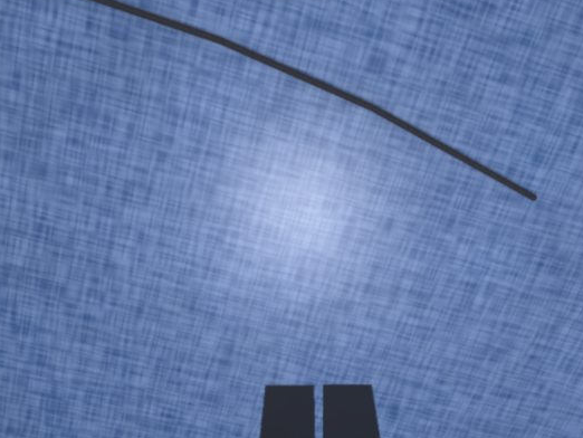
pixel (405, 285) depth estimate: 35 cm
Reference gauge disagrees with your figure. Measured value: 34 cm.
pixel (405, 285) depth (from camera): 34 cm
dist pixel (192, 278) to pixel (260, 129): 9 cm
